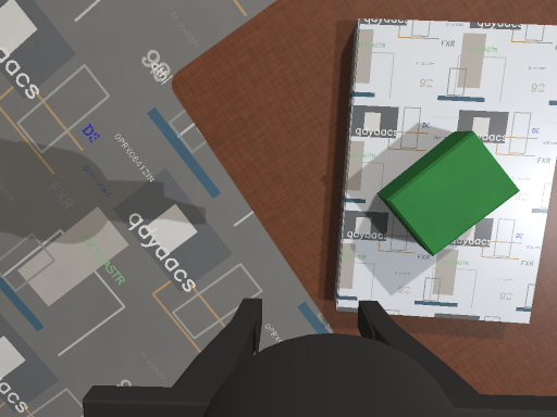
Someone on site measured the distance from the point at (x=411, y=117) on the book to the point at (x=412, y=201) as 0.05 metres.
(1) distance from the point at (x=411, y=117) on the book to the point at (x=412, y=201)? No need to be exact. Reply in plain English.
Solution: I get 0.05 metres.
